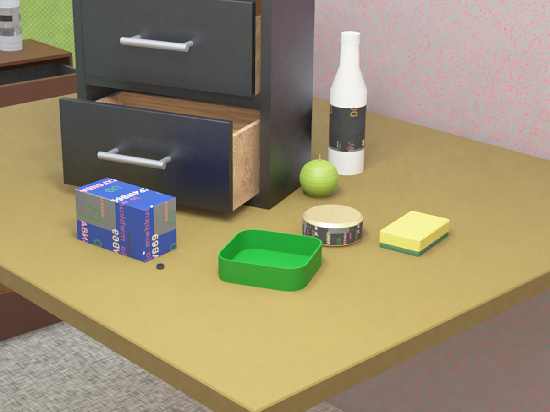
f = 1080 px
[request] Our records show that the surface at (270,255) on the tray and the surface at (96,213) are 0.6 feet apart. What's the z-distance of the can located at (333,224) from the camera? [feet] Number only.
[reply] 3.6
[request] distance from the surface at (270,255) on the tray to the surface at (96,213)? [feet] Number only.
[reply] 0.6
